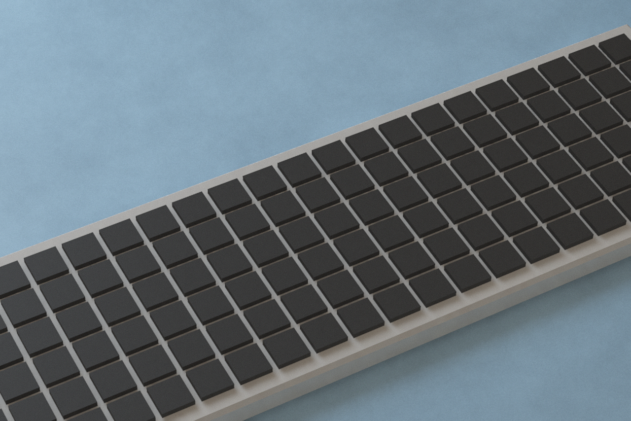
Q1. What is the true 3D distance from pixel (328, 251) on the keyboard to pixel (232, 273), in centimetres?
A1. 4.6 centimetres

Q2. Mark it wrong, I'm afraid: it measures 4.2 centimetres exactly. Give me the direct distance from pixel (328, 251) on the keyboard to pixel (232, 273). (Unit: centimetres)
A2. 4.2 centimetres

